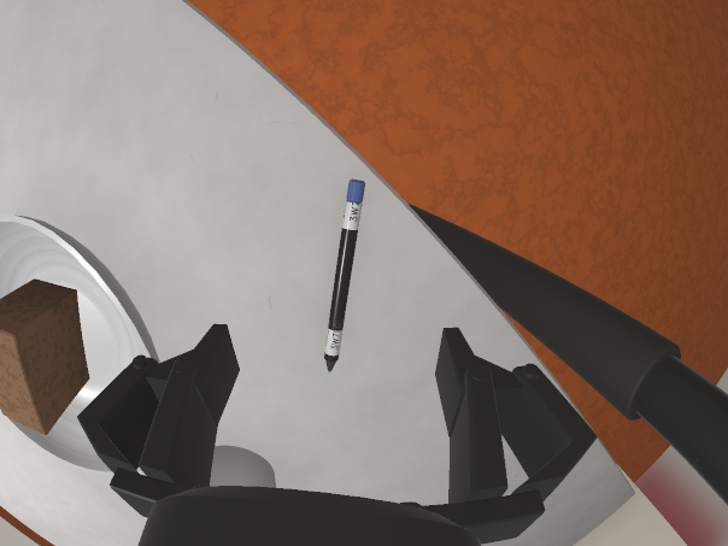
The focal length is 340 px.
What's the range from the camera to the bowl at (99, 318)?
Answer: 15.1 cm
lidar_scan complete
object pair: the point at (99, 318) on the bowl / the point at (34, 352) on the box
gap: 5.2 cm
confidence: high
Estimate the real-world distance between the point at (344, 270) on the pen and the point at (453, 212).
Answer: 110 cm
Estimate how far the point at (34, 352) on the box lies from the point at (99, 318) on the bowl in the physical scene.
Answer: 5.2 cm
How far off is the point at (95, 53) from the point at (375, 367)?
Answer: 25 cm
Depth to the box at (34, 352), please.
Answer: 11.1 cm
